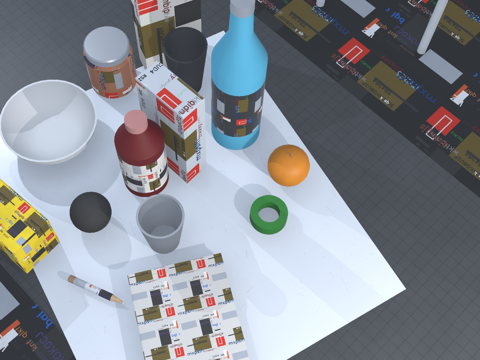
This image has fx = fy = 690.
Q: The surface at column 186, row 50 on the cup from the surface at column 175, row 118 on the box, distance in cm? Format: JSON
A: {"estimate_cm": 23}
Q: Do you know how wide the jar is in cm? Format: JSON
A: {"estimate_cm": 7.2}
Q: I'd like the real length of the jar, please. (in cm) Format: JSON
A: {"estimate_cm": 11.2}
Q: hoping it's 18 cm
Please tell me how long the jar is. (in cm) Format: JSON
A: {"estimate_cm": 11.2}
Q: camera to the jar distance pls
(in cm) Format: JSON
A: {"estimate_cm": 102.4}
